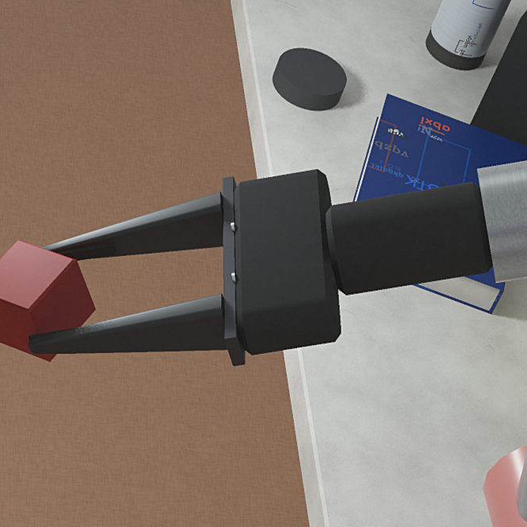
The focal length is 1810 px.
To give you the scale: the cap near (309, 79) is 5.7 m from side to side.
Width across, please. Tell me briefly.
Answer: About 5.7 centimeters, going by the photo. Is 5.7 m a typo?
